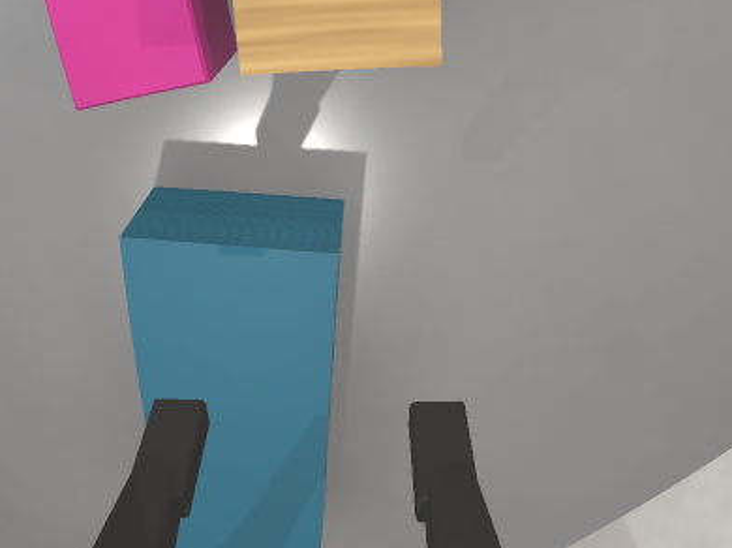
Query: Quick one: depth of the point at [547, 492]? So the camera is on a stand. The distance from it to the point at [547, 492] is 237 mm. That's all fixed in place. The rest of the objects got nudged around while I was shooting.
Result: 237 mm.
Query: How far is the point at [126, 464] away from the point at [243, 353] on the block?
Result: ~100 mm.
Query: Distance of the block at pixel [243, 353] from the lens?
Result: ~169 mm.
